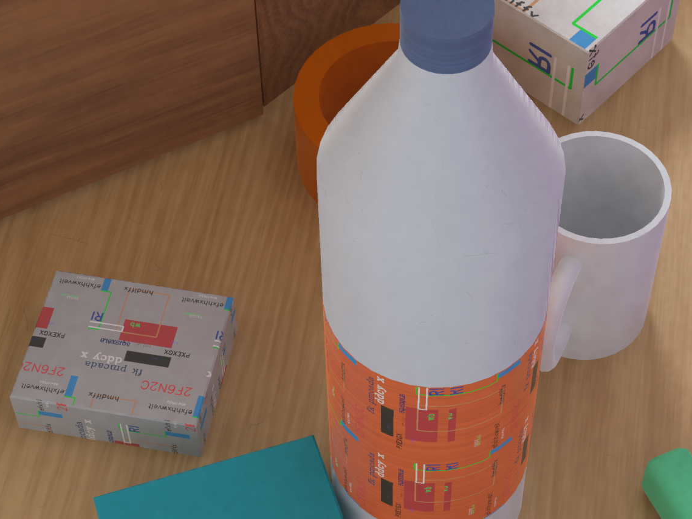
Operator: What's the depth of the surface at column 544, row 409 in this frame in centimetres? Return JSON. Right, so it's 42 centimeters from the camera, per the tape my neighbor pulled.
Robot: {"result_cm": 42}
